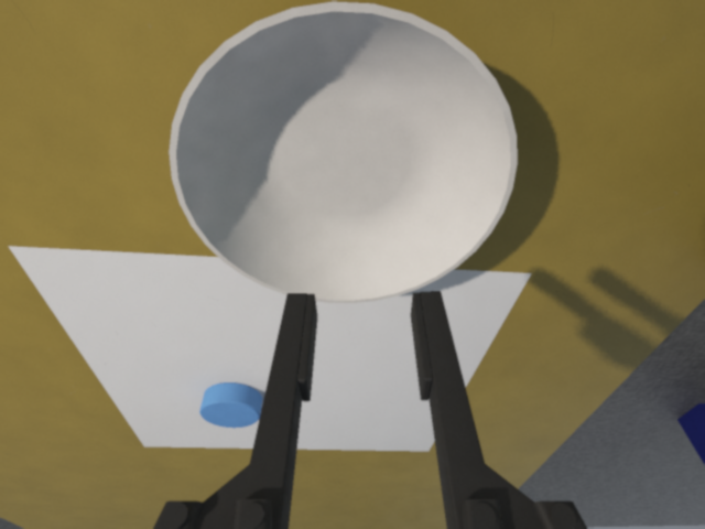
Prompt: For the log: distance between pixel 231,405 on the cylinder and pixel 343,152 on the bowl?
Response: 28 centimetres.

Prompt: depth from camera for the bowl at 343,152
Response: 22.2 centimetres.

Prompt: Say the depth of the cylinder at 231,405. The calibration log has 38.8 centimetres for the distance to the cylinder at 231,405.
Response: 38.8 centimetres.

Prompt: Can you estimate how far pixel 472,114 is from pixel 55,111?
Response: 20.8 centimetres.

